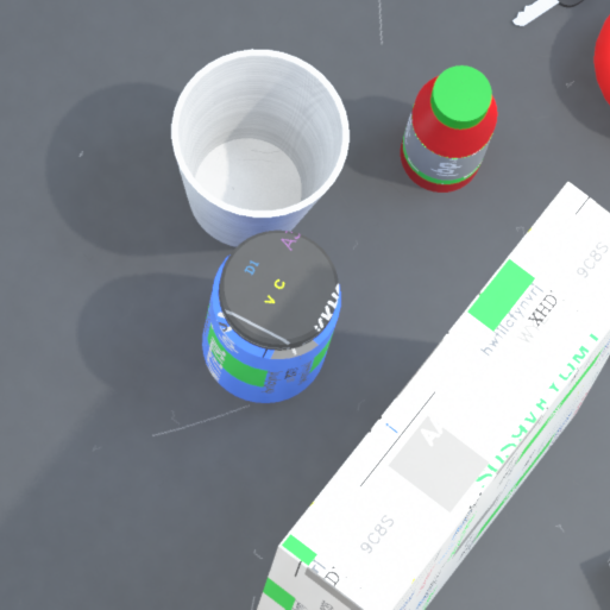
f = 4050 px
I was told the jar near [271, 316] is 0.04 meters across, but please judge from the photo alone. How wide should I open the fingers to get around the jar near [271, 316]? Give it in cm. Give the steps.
Distance ≈ 200.2 cm
Edges: (210, 301), (331, 331)
Size in pixels = √((331 − 210)² + (331 − 301)²) = 125 px
True size = distance × size in pixels / focal length = 200.2 × 125 / 4050 = 6.2 cm
